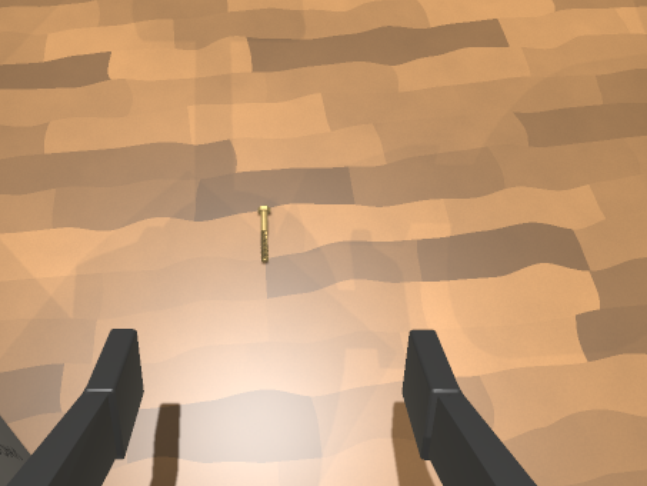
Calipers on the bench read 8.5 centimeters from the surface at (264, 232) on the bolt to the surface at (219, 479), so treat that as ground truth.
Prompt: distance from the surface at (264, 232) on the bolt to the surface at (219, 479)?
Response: 8.5 centimeters

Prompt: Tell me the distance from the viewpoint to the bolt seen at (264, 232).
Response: 21.5 centimeters

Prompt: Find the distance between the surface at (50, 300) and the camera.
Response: 20.2 centimeters

